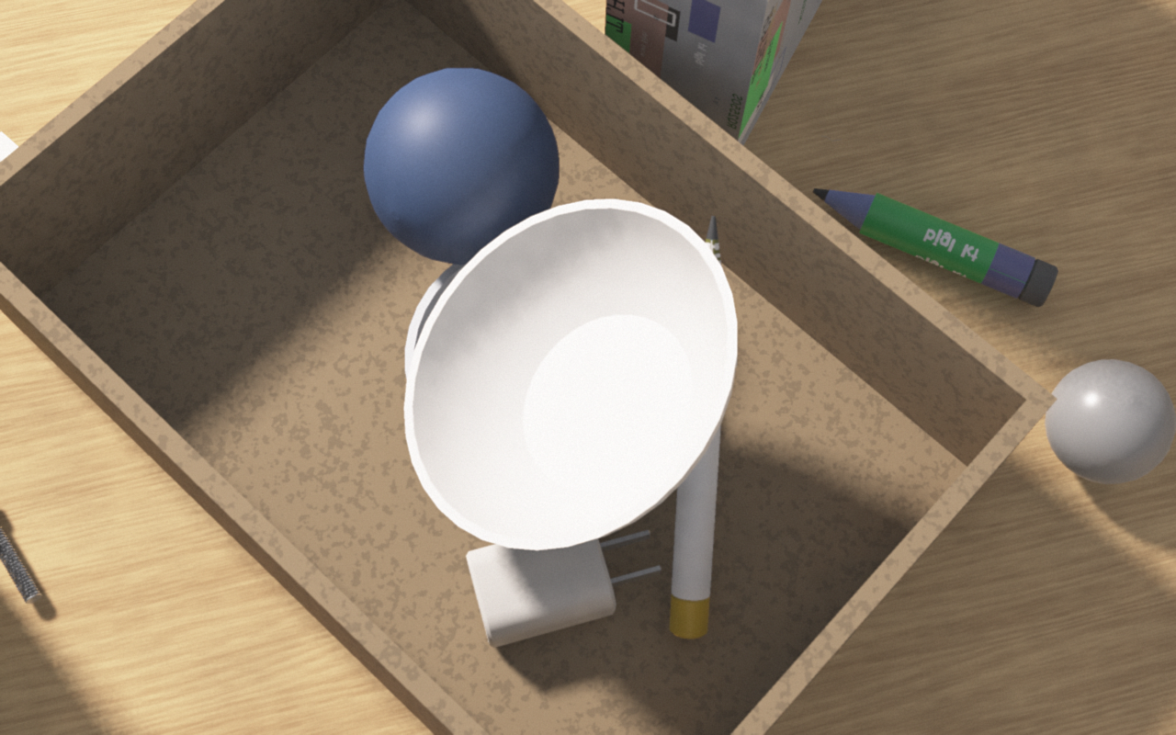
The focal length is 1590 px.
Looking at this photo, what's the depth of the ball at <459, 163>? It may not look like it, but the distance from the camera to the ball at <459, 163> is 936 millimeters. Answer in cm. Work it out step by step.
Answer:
Distance ≈ 93.6 cm (your figure)
No estimate is needed, so the answer is 93.6 cm.
